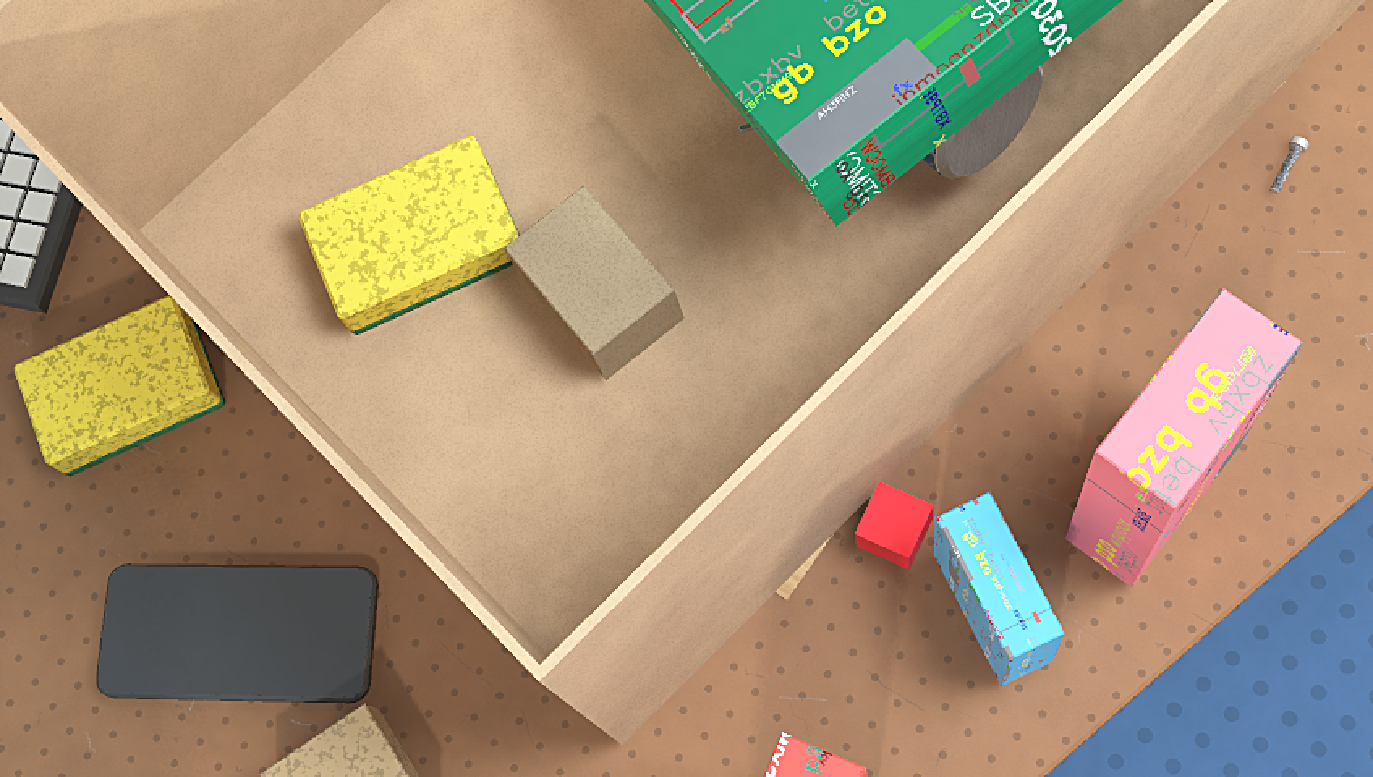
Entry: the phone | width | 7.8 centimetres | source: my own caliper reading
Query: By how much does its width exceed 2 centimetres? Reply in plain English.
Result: It works out to 5.8 centimetres.
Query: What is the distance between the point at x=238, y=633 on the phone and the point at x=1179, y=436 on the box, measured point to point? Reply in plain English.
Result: The vector from the point at x=238, y=633 on the phone to the point at x=1179, y=436 on the box has a length of 54.8 centimetres.
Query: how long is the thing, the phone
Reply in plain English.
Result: The longest visible dimension of the phone is 16.2 centimetres.
